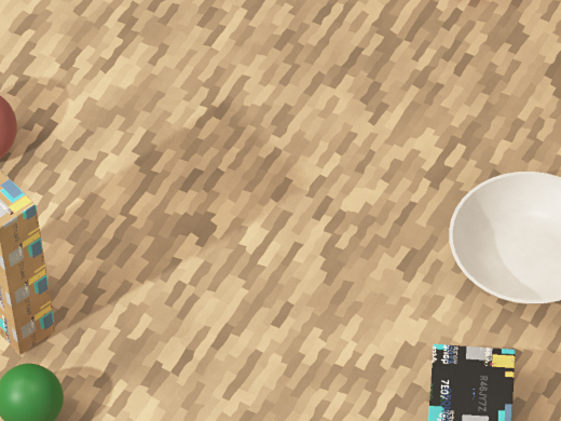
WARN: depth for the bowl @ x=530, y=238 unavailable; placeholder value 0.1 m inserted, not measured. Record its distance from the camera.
2.3 m.
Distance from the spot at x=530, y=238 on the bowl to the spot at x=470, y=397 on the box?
0.2 m.
